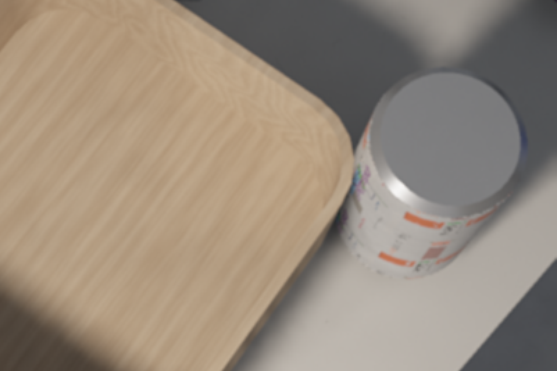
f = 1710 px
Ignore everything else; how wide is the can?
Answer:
The true width of the can is 62 mm.
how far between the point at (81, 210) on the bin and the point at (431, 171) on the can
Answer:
The vector from the point at (81, 210) on the bin to the point at (431, 171) on the can has a length of 189 mm.
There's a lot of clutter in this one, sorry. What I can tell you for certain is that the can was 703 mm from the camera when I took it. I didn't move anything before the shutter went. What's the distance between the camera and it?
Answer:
The depth of the can is 703 mm.
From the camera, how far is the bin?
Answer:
The bin sits 821 mm from the camera.
